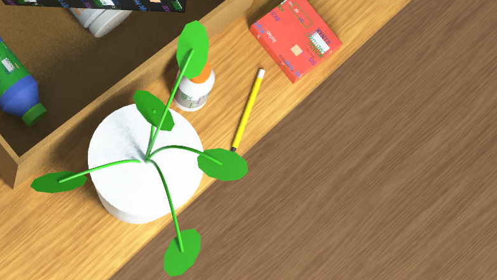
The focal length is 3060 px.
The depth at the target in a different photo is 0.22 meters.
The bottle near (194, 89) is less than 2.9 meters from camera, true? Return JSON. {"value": false}
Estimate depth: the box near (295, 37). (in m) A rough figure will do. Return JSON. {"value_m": 3.8}
